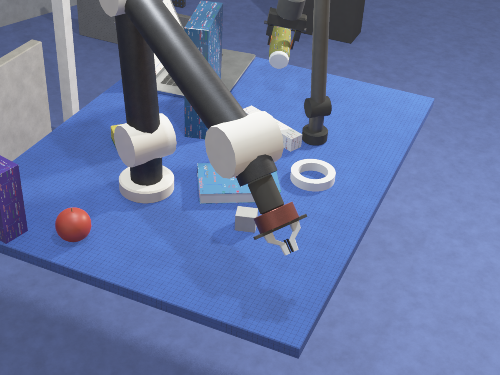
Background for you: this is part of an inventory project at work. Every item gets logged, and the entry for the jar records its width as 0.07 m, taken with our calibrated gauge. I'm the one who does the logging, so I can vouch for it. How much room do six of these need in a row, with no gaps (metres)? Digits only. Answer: 0.42
